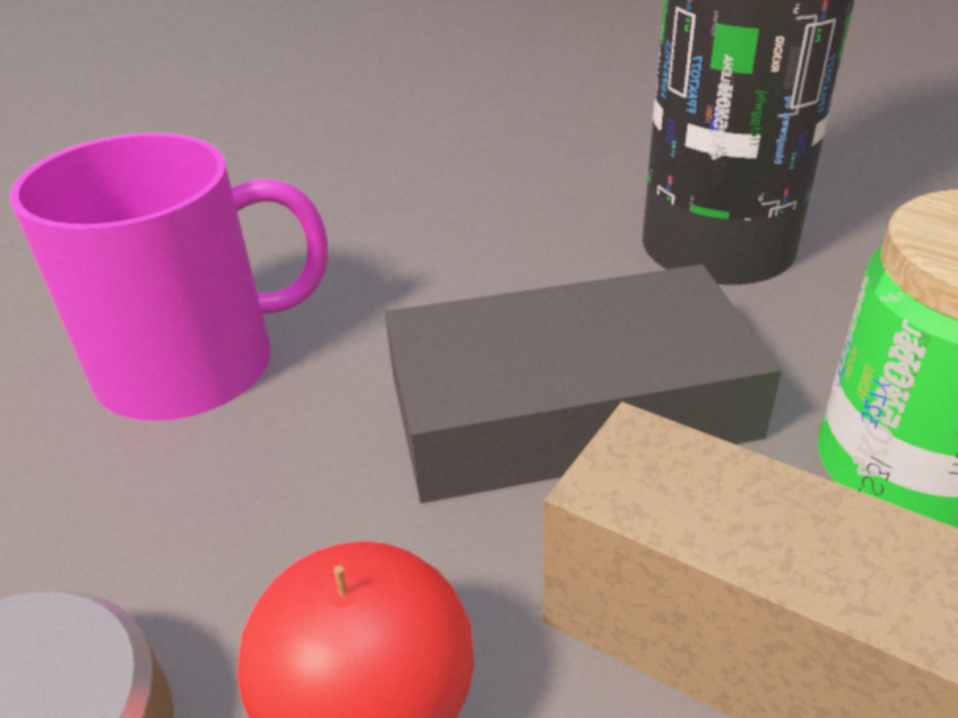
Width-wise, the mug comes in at 114 mm.
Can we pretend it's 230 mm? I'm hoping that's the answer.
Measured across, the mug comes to 114 mm.
